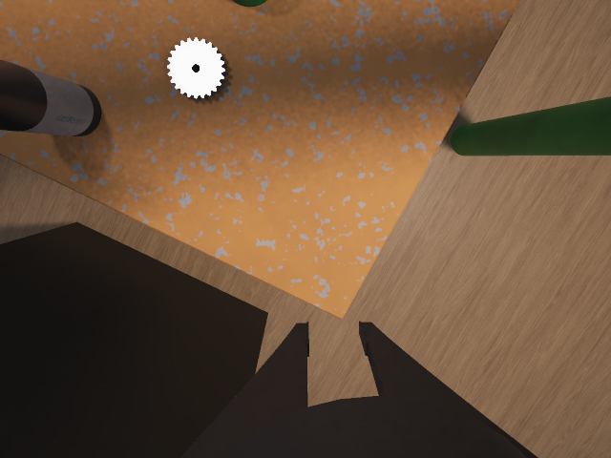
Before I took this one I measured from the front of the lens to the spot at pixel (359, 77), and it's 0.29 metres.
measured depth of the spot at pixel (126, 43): 0.284 metres
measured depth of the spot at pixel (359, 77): 0.29 metres
